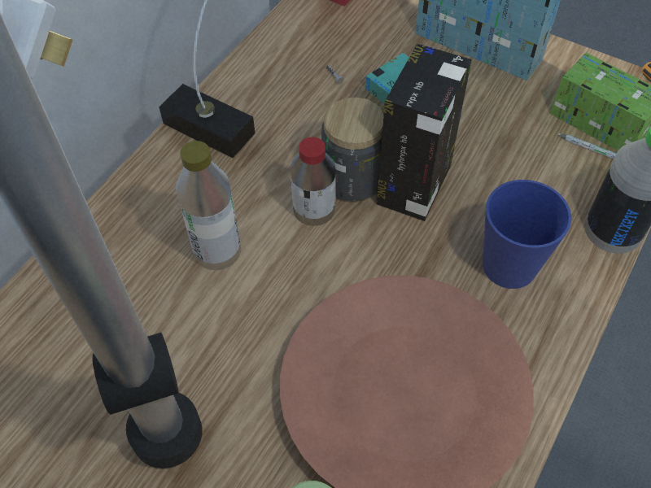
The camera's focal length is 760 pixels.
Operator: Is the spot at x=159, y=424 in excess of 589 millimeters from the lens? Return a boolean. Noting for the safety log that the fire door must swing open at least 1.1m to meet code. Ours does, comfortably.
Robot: true
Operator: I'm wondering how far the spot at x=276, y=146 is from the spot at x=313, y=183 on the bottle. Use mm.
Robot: about 161 millimeters
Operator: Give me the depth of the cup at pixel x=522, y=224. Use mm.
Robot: about 889 millimeters
